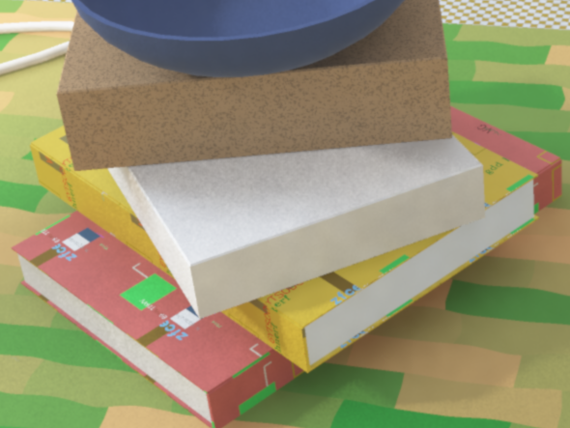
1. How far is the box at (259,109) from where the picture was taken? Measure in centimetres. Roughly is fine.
76 cm.
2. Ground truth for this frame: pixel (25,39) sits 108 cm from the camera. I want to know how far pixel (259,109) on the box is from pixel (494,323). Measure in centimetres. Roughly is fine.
16 cm.
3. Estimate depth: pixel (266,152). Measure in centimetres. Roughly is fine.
77 cm.
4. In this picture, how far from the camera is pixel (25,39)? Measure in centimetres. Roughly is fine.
108 cm.
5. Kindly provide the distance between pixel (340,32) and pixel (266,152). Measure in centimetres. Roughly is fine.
10 cm.
